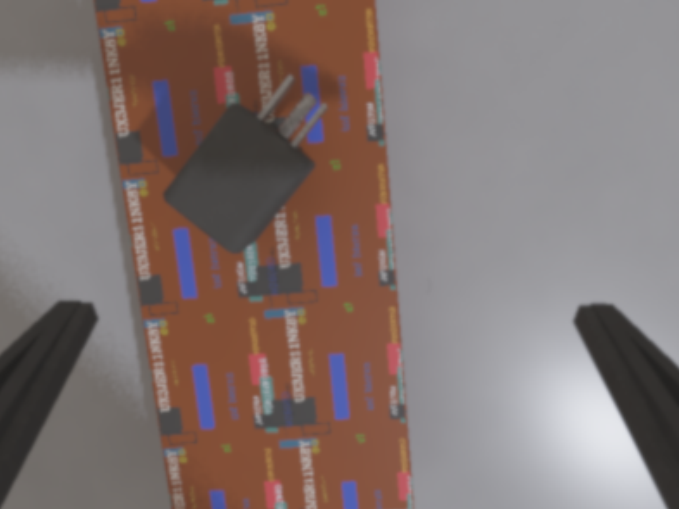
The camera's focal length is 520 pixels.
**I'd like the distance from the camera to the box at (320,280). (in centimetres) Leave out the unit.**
18.6

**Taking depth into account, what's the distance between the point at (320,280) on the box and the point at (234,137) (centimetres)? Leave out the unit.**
6.3

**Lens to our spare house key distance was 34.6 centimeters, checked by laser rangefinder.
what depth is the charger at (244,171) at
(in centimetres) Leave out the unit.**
14.7

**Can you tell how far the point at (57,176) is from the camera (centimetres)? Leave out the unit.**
21.3

